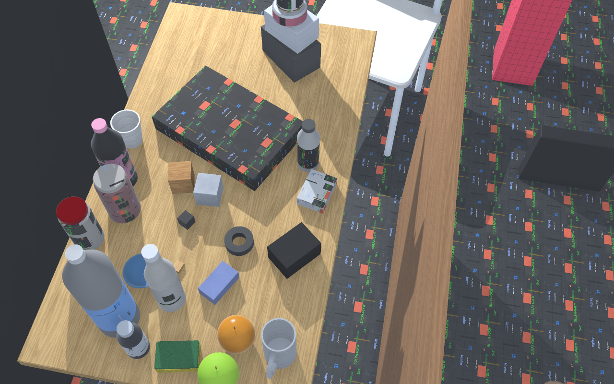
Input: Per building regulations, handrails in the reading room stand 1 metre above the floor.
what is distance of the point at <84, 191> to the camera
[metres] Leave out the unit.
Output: 2.07
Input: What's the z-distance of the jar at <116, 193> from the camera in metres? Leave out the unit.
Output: 1.36
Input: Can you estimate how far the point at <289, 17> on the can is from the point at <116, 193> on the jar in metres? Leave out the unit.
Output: 0.58
